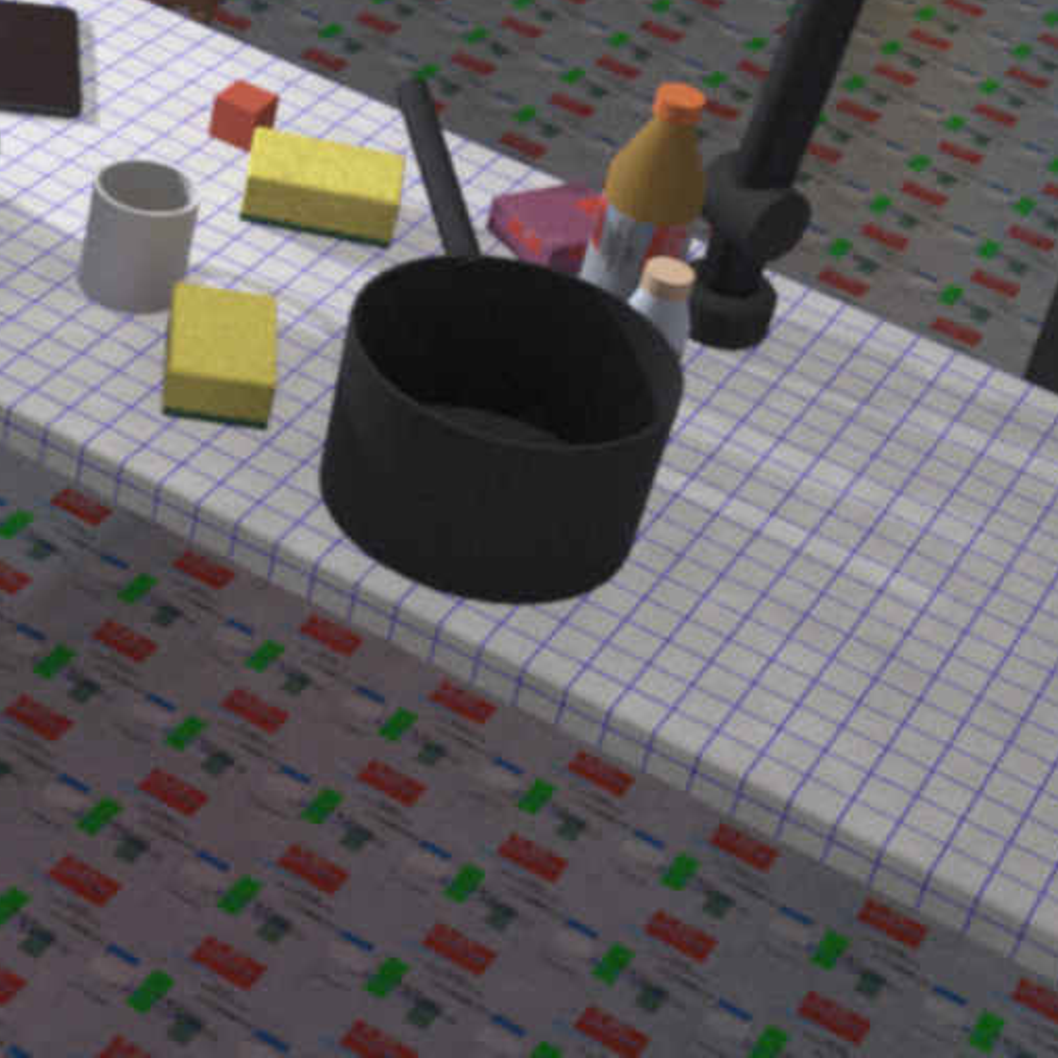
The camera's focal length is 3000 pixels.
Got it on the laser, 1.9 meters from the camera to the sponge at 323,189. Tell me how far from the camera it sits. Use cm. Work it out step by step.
Distance: about 190.0 cm (your figure)
No estimate is needed, so the answer is 190.0 cm.
